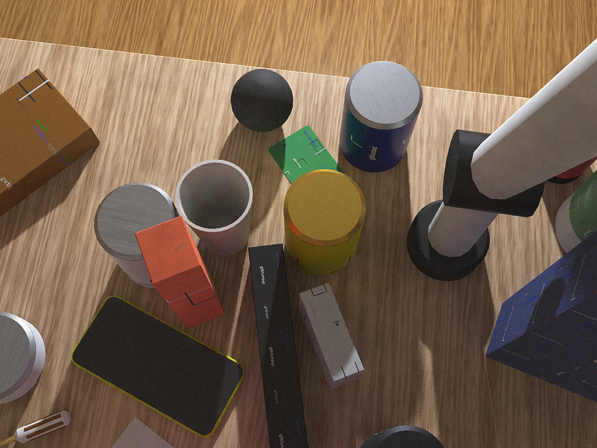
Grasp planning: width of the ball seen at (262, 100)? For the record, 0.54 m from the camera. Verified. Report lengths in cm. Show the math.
Depth = 54.0 cm (your figure)
Edges: (231, 100), (292, 100)
Size in pixels = 292 - 231 = 61 px
Focal length ≈ 690 px
Physical size = depth × size in pixels / focal length = 54.0 × 61 / 690 = 4.8 cm
